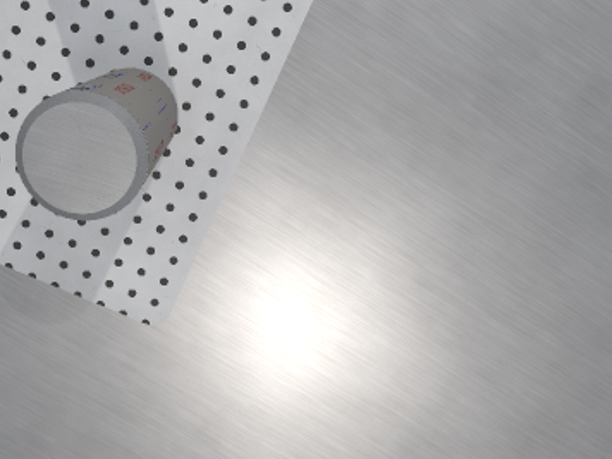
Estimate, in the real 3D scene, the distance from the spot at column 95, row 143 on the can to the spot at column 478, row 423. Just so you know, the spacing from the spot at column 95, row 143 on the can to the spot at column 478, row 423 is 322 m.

322 m can't be right. It looks like about 322 millimetres.

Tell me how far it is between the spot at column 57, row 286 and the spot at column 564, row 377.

322 millimetres

